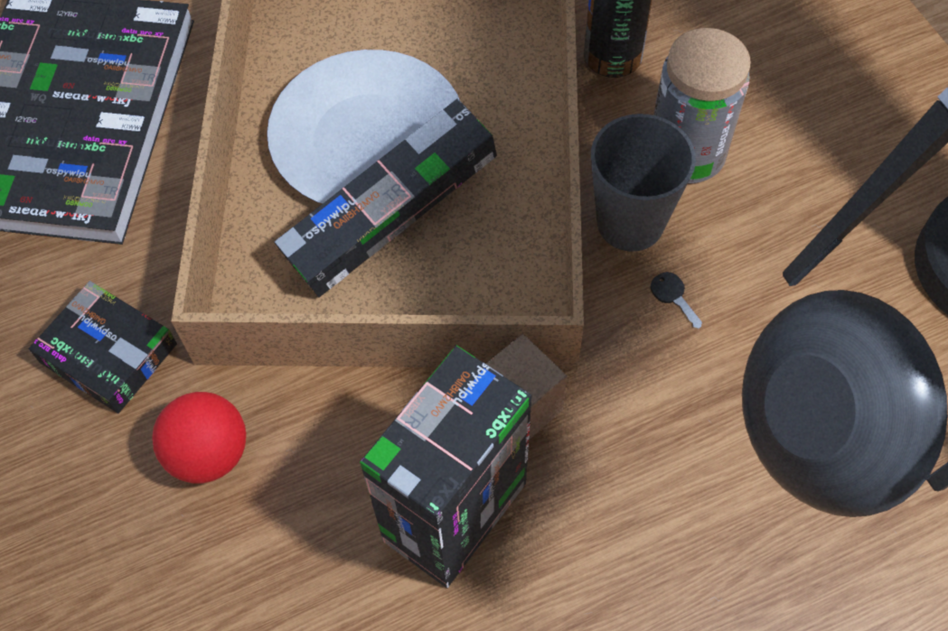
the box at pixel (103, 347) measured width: 86 mm
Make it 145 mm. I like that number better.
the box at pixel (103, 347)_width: 86 mm
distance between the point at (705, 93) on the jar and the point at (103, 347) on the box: 498 mm
